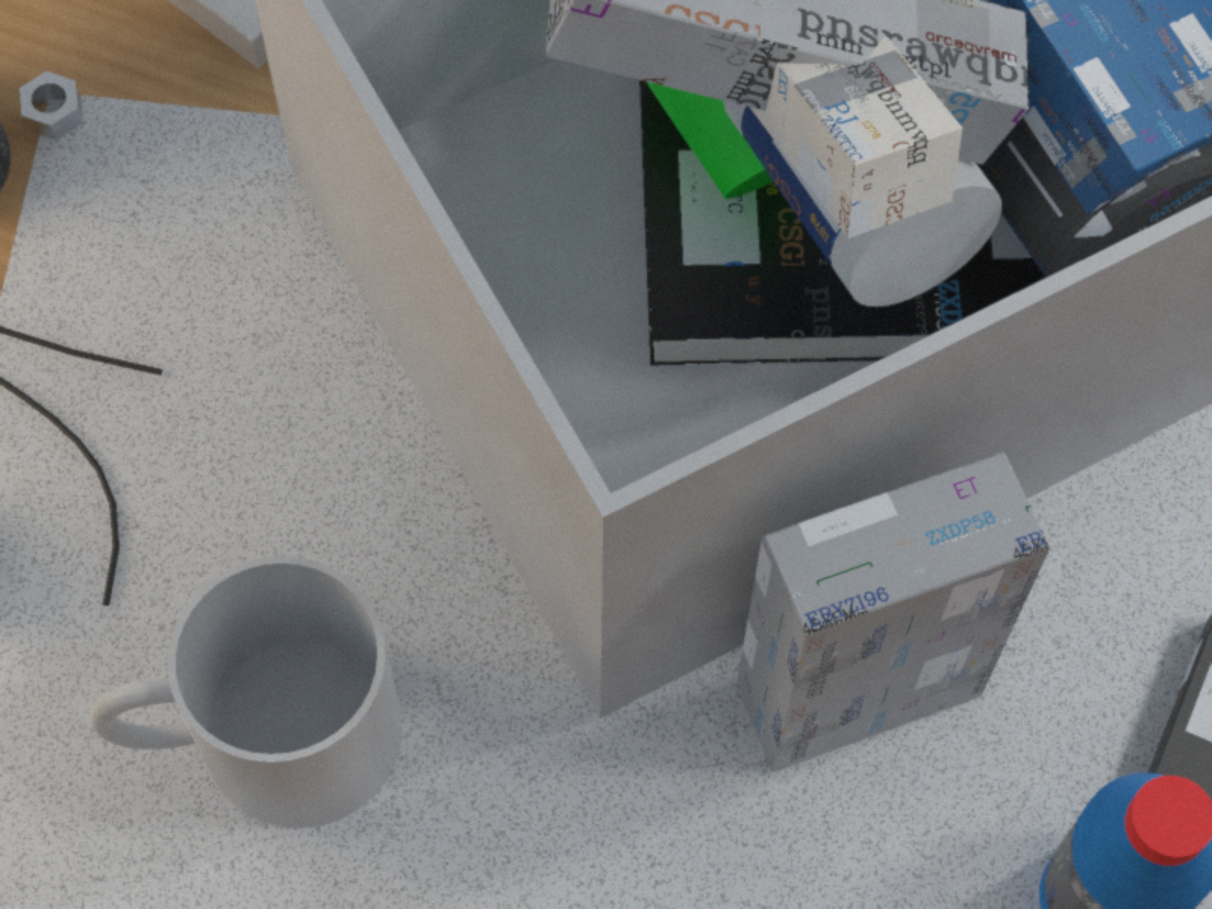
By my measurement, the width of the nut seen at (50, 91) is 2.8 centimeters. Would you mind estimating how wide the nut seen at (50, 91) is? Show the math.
Real size ≈ 2.8 cm (as stated)
There's nothing to calculate: the width is 2.8 cm.
